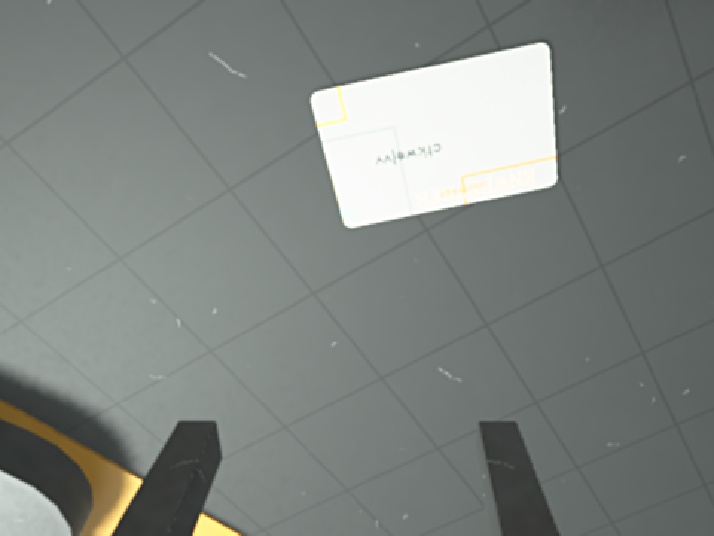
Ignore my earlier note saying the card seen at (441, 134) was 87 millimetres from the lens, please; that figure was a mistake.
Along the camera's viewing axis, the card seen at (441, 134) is 206 millimetres out.
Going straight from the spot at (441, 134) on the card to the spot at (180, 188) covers 101 millimetres.
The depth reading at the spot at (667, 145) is 207 millimetres.
